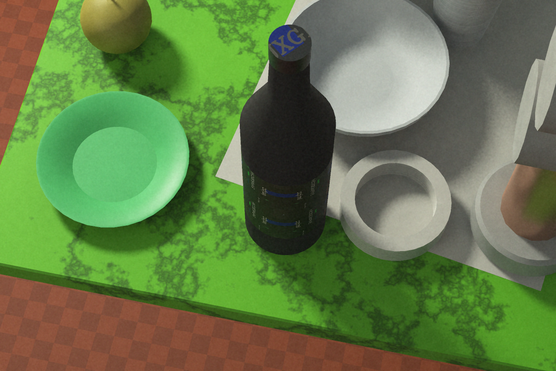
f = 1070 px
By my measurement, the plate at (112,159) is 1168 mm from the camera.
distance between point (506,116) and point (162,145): 385 mm.
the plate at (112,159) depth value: 1168 mm.
